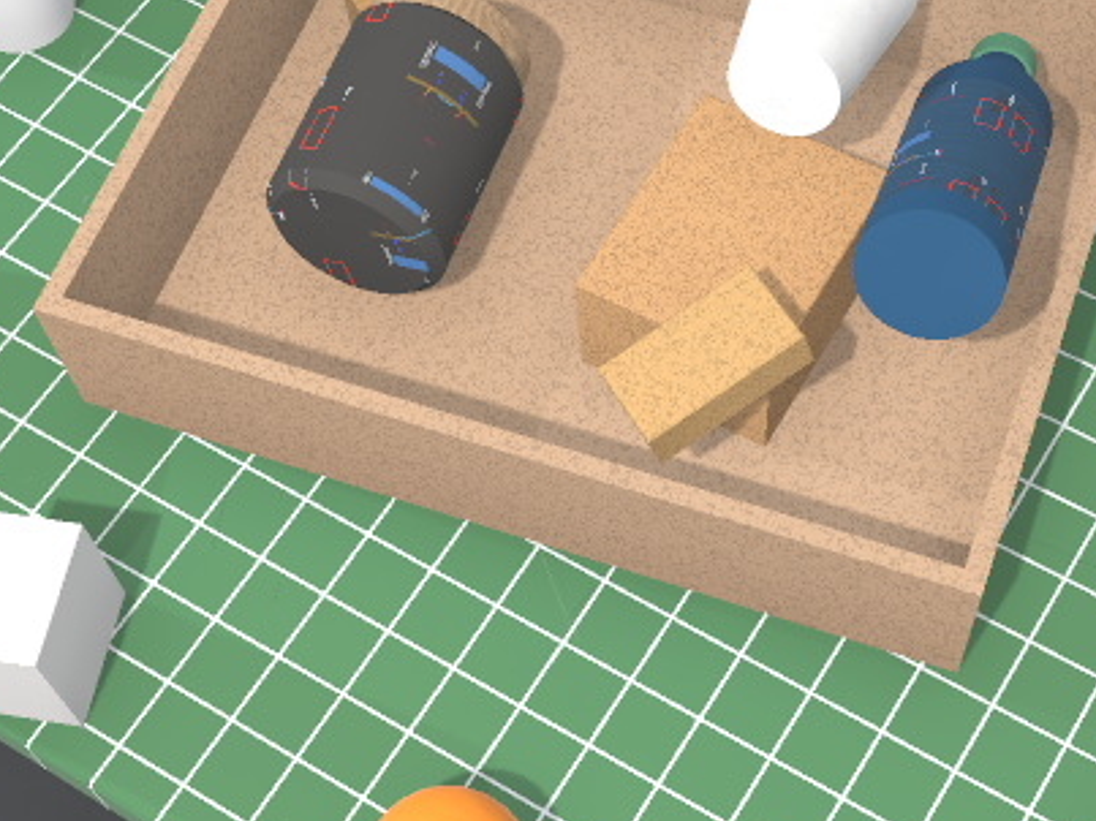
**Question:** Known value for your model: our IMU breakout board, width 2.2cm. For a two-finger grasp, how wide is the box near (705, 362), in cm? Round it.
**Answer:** 5cm.

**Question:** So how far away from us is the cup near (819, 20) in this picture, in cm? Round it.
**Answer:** 80cm.

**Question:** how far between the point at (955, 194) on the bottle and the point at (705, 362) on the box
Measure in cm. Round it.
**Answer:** 12cm.

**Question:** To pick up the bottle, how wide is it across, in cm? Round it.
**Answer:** 6cm.

